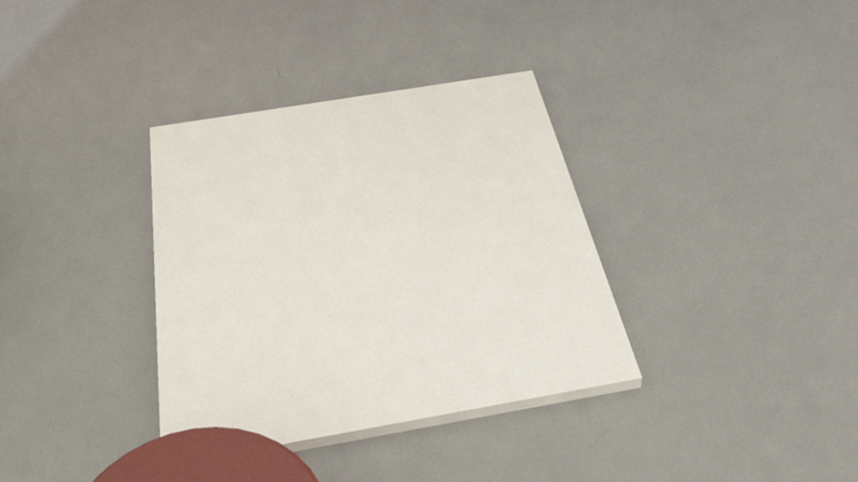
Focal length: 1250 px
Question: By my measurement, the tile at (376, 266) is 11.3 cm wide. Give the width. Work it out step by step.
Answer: True span ≈ 11.3 cm (your figure)
There's nothing to calculate: the width is 11.3 cm.
